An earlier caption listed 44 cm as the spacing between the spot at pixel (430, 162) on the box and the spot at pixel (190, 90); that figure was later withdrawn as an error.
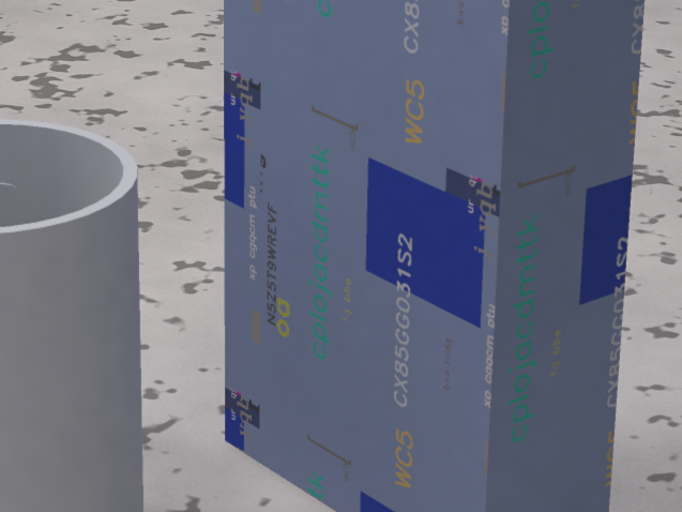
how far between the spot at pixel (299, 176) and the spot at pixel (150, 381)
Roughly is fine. roughly 11 cm
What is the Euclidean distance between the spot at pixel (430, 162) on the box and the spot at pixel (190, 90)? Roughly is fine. roughly 35 cm
